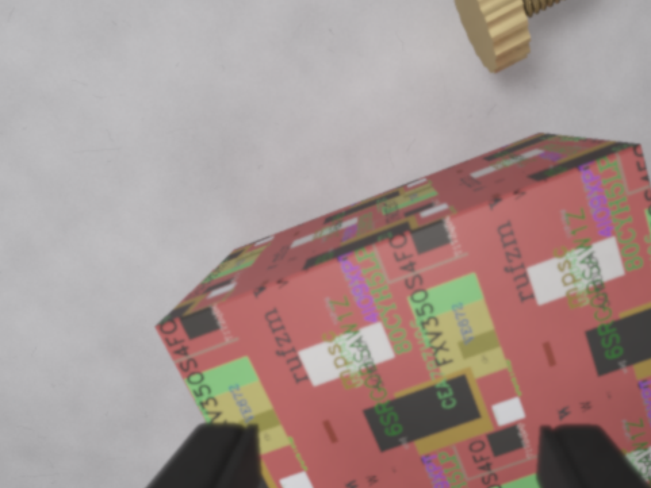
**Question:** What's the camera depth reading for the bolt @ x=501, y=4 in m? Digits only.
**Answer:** 0.175

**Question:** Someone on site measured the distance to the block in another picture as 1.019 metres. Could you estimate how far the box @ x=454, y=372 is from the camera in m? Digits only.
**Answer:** 0.148

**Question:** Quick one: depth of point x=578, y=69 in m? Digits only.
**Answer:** 0.211

